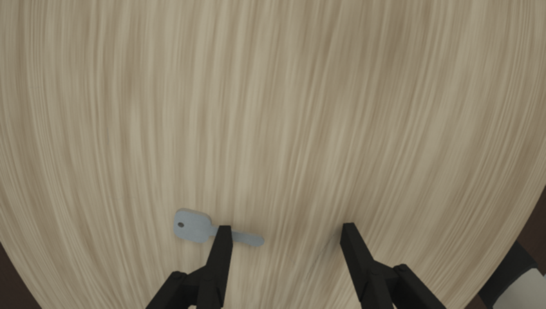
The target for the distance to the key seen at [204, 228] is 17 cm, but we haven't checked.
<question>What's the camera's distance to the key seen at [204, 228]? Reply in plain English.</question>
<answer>The key seen at [204, 228] sits about 15 cm away.</answer>
